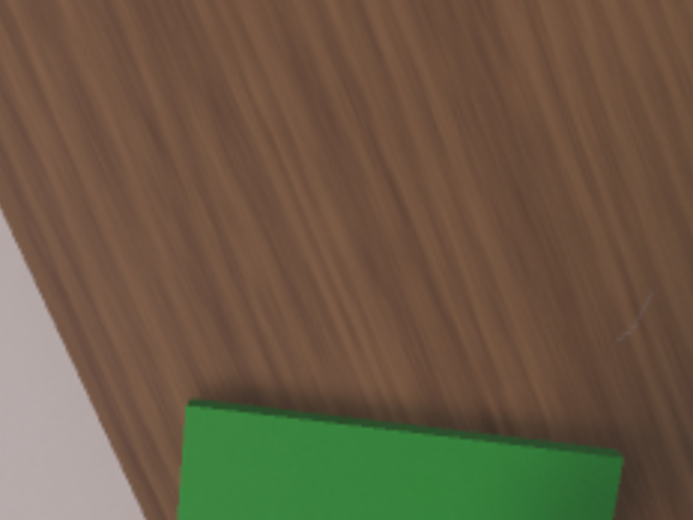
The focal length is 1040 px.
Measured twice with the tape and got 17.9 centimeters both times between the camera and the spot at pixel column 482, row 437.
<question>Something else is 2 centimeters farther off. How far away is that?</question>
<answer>19.9 centimeters.</answer>
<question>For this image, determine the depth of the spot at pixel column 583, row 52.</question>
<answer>17.2 centimeters.</answer>
